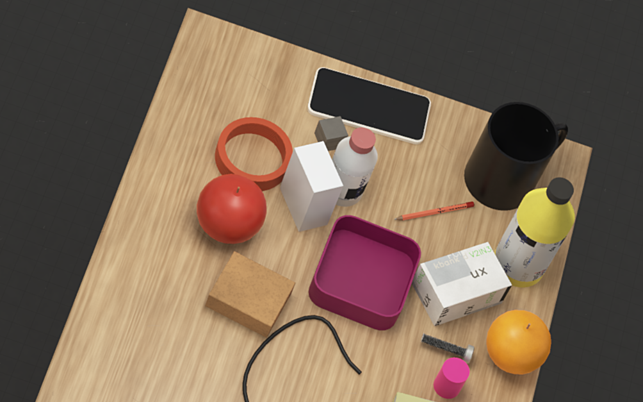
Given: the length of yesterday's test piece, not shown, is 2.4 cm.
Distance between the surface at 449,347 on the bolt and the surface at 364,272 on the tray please 14 cm
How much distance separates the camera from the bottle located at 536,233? 257 cm
